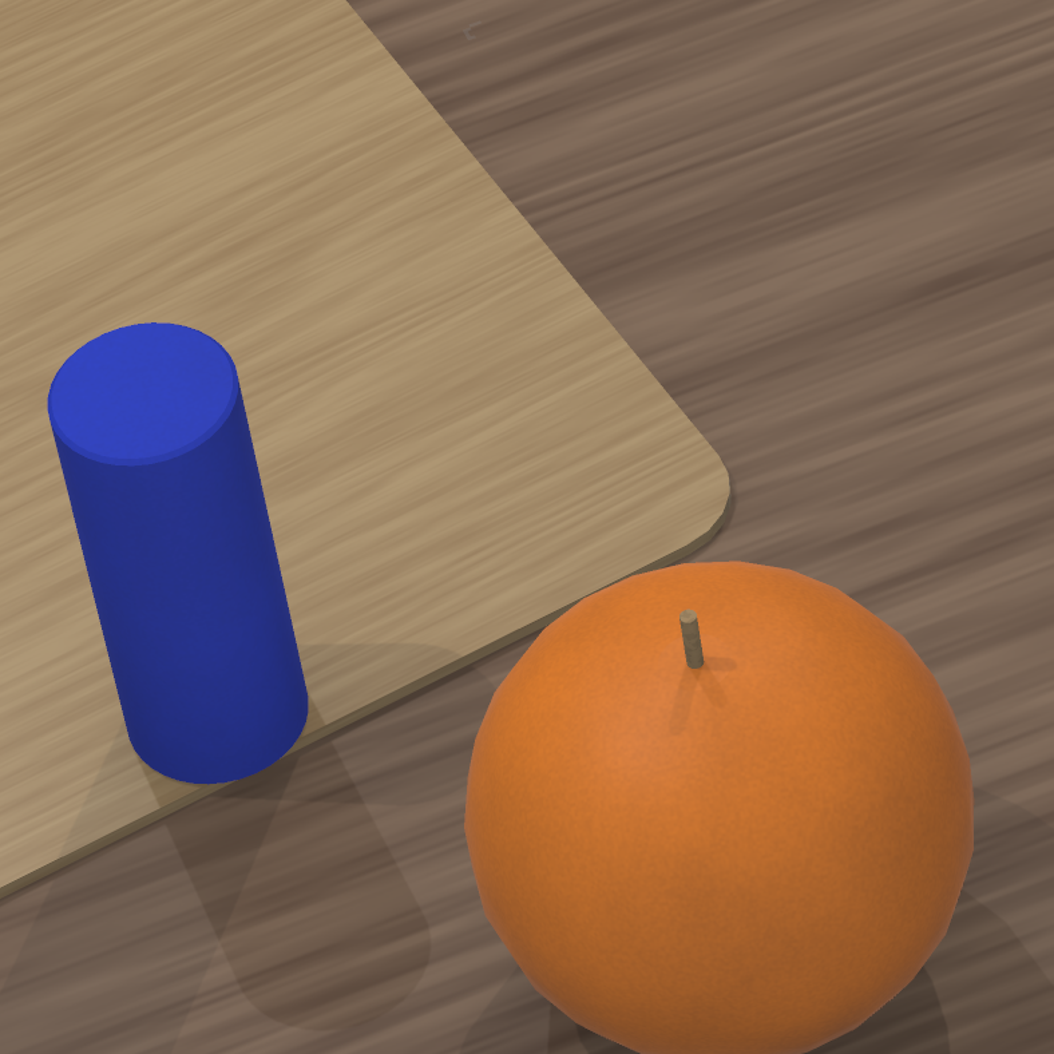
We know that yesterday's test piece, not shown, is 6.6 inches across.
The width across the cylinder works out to 1.1 inches.
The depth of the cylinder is 43 inches.
